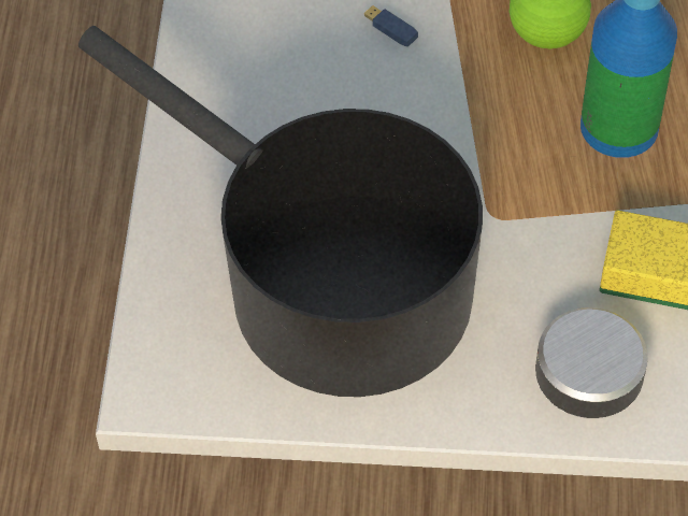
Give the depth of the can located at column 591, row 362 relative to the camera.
The camera is 1.5 meters from the can located at column 591, row 362.

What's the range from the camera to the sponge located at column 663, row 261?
It's 1.55 meters away.

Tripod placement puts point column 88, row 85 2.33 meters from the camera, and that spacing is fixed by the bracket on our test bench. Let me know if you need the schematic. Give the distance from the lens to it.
That's given as 2.33 meters.

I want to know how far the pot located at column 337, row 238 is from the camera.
The depth is 1.48 meters.

